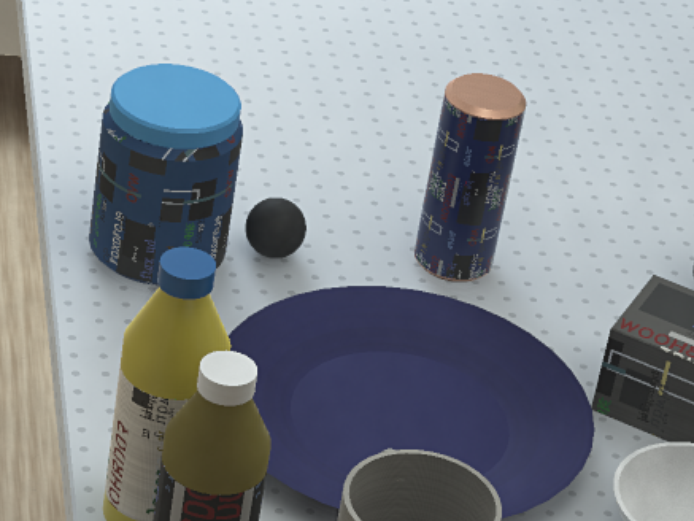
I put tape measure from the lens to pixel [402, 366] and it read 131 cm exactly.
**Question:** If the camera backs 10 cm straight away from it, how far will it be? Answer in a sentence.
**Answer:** That comes to 141 cm.

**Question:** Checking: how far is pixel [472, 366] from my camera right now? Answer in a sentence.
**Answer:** Seen from the camera, pixel [472, 366] lies at a depth of 131 cm.

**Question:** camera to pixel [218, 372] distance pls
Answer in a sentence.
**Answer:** The range from the camera to pixel [218, 372] is 109 cm.

